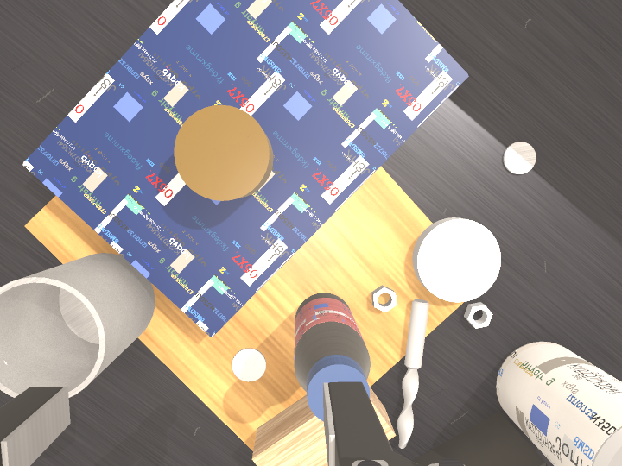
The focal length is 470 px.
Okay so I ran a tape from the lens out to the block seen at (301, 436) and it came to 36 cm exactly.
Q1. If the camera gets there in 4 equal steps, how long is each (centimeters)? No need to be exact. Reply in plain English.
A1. Going by the figure you gave, it's 9 cm.

